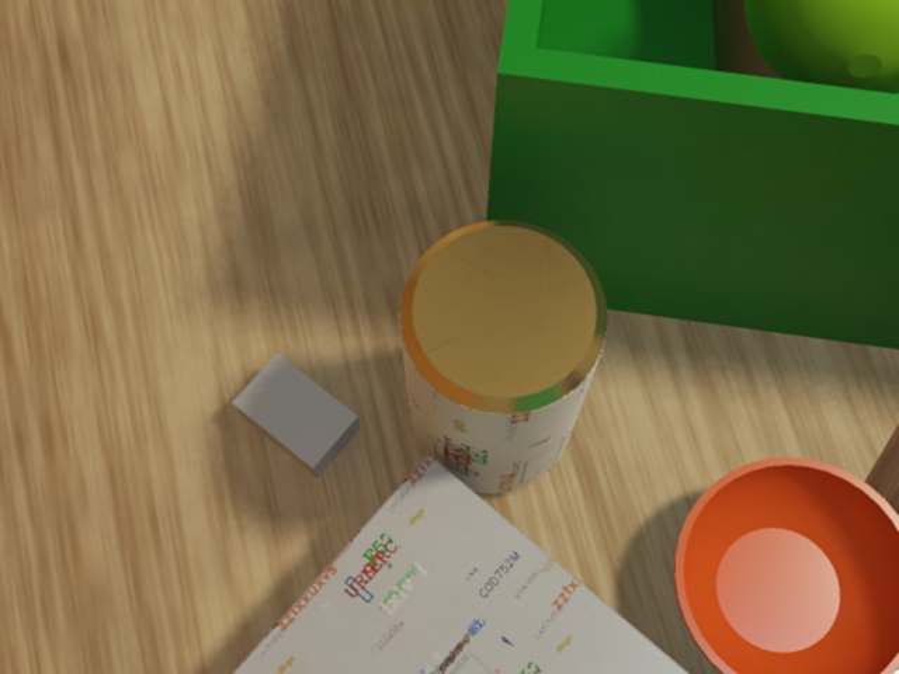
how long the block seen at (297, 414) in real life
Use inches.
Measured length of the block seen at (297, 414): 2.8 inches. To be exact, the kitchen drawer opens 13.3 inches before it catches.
The longest visible dimension of the block seen at (297, 414) is 2.8 inches.
